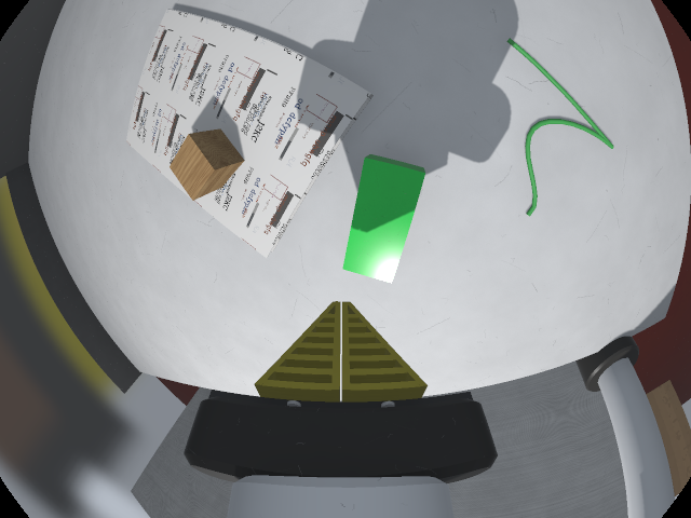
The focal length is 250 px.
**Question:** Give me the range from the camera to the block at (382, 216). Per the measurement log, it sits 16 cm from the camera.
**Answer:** 16 cm

